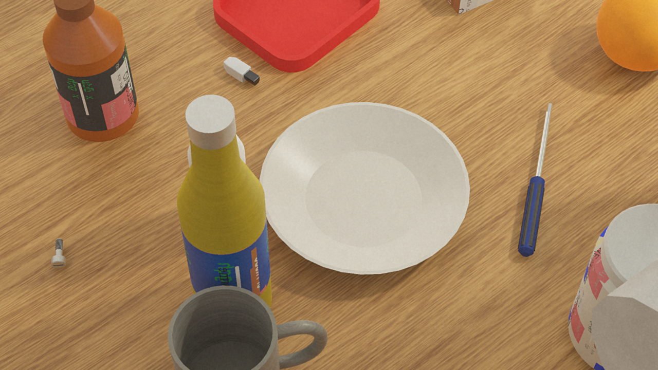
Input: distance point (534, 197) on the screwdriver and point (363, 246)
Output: It comes to 147mm.
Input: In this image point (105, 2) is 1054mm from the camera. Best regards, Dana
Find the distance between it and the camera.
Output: That's given as 1054mm.
